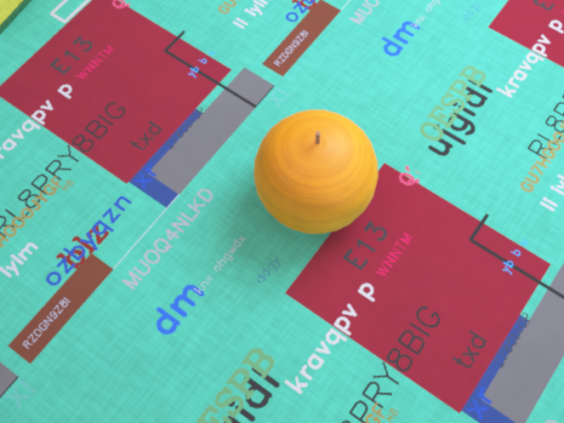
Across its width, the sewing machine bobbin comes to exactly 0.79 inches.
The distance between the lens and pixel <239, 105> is 20 inches.
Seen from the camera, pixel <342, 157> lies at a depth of 17 inches.
